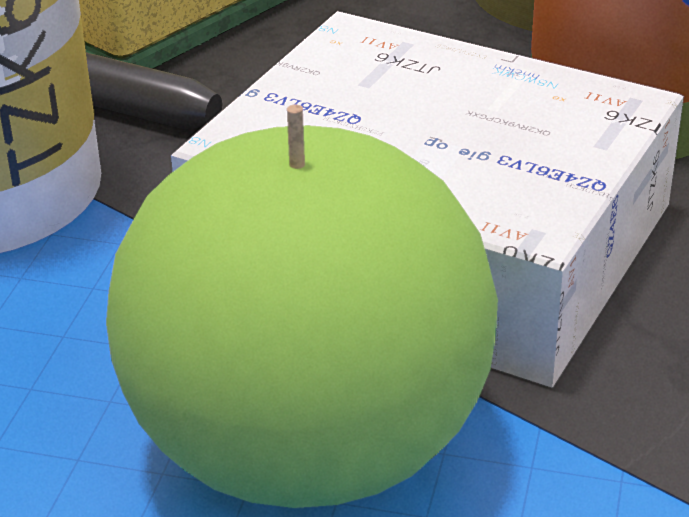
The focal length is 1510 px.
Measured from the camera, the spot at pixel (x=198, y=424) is 23 cm away.
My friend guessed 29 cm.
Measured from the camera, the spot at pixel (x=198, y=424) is 23 cm away.
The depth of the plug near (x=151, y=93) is 35 cm.
